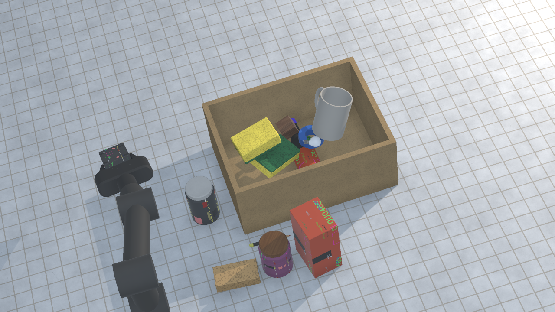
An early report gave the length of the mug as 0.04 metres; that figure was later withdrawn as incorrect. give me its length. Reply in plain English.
About 0.13 metres.
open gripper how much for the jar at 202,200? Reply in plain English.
roughly 0.07 metres
